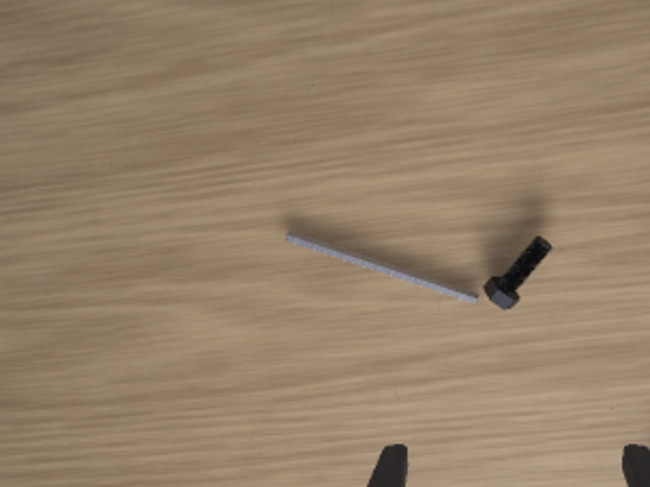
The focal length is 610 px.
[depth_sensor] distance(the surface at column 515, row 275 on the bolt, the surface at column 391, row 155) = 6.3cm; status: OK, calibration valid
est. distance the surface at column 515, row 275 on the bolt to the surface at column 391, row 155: 6.3cm
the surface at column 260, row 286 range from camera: 25.6cm
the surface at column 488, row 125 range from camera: 20.9cm
